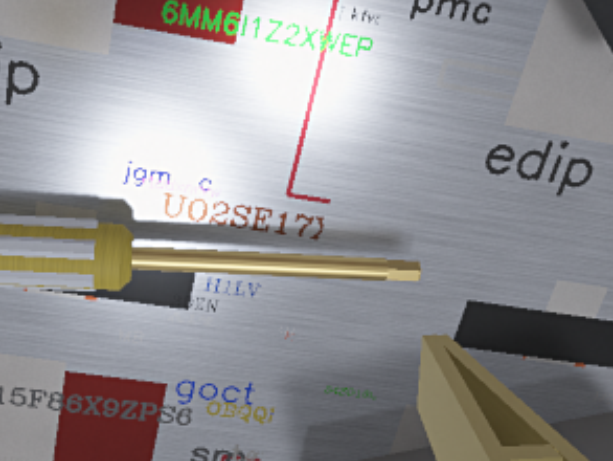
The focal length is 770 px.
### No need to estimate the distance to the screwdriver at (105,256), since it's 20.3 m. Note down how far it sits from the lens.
That 20.3 m doesn't fit this picture. I'd estimate 20.3 cm.

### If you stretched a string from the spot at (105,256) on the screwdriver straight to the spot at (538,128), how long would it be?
roughly 12.8 cm

